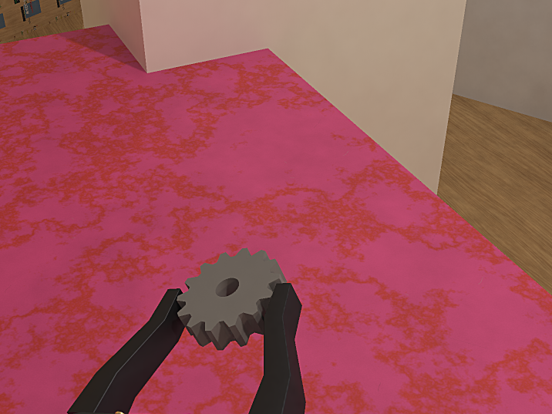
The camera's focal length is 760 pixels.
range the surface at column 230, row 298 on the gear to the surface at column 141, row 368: 54 millimeters
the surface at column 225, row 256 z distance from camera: 396 millimeters
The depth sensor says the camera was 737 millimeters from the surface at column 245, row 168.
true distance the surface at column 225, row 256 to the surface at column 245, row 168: 347 millimeters
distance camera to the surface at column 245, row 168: 737 millimeters
